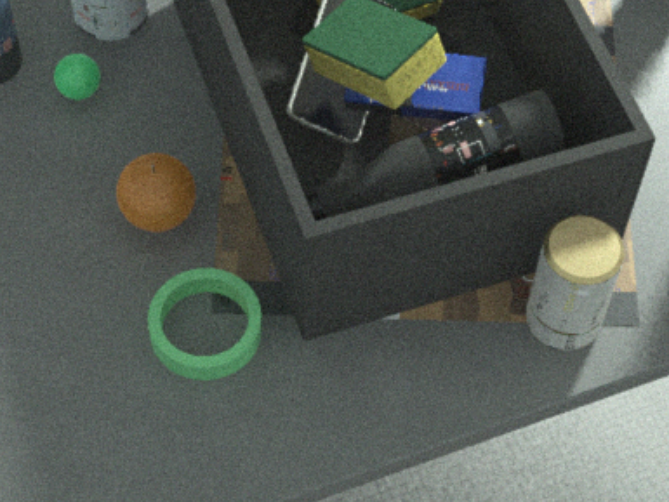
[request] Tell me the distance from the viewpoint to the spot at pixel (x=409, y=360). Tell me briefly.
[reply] Close to 1.39 meters.
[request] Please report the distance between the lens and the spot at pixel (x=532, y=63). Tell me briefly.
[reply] About 1.5 meters.
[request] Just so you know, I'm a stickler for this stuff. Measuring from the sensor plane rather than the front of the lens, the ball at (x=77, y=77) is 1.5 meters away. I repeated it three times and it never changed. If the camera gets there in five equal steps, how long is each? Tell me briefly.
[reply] That would be 0.3 meters.
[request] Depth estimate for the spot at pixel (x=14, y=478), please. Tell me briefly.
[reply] 1.33 meters from the camera.
